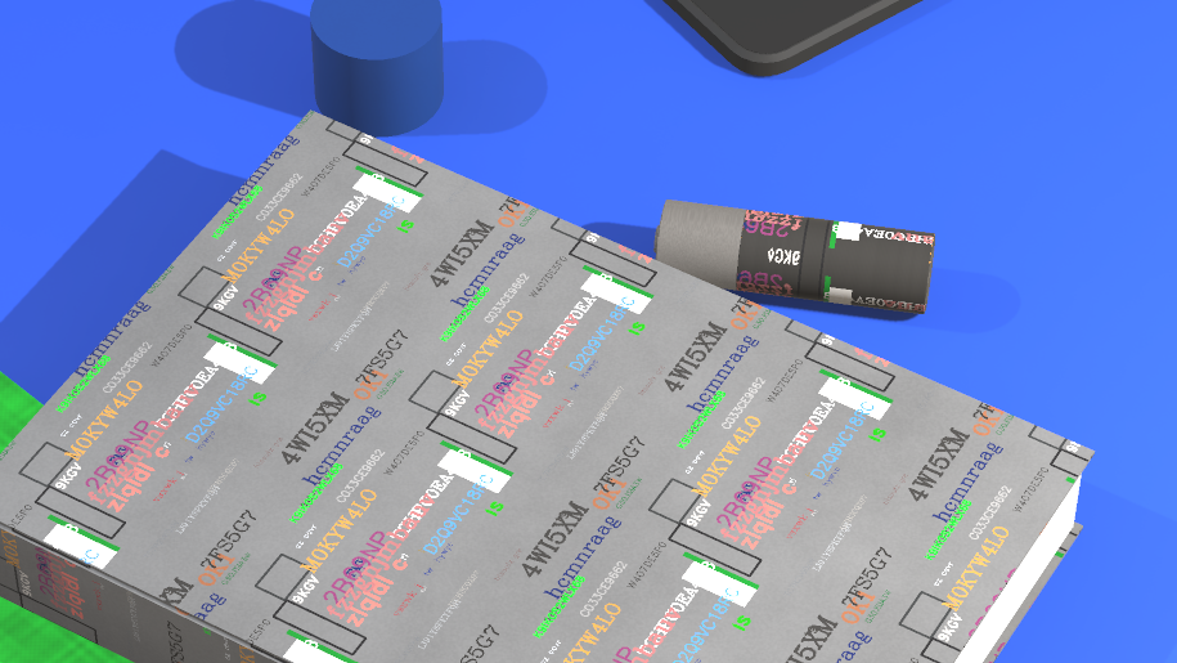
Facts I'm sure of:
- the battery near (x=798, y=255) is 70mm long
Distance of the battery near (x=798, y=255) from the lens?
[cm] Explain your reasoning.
Physical span ≈ 7.0 cm (as stated)
Edges: (655, 239), (930, 273)
Span in pixels = √((930 − 655)² + (273 − 239)²) = 277 px
Focal length ≈ 4130 px
Distance = focal length × physical span / span in pixels = 4130 × 7.0 / 277 = 104.4 cm
